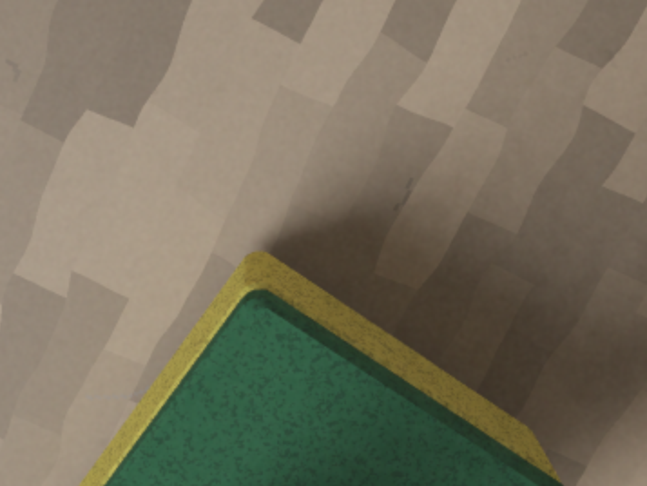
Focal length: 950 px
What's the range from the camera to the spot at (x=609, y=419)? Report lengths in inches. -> around 7 inches
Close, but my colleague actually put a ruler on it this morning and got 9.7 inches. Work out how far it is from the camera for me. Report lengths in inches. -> 9.7 inches
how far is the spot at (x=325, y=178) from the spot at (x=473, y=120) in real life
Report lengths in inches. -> around 1.4 inches
